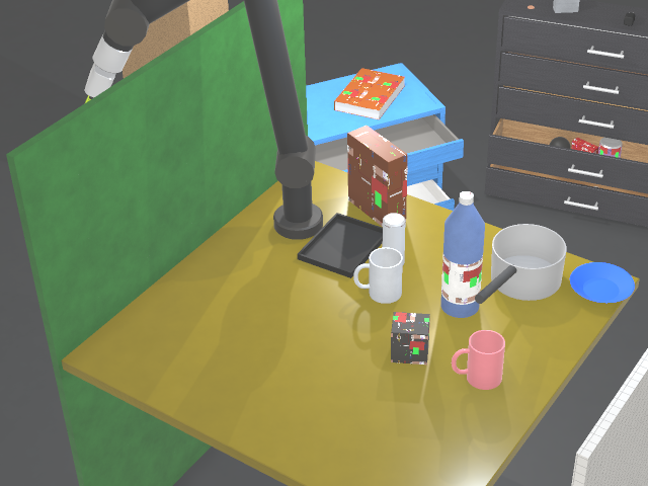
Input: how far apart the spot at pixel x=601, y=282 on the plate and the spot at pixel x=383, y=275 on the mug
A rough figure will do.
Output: 0.5m
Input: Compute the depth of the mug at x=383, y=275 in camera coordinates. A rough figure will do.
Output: 2.8m
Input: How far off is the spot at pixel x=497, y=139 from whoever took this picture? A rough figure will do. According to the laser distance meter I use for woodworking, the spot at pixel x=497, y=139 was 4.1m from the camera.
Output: 4.1m
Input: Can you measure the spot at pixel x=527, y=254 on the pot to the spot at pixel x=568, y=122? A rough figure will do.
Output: 1.3m
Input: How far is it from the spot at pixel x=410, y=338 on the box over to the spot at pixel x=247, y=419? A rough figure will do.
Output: 0.4m
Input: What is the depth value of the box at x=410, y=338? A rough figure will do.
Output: 2.6m
